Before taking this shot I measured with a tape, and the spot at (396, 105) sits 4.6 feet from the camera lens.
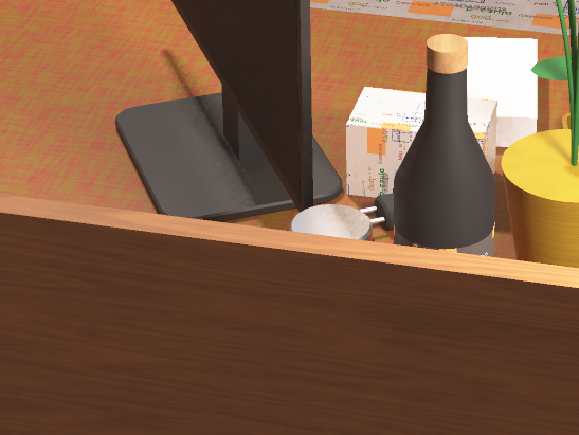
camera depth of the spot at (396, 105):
4.6 feet
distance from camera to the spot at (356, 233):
3.9 feet
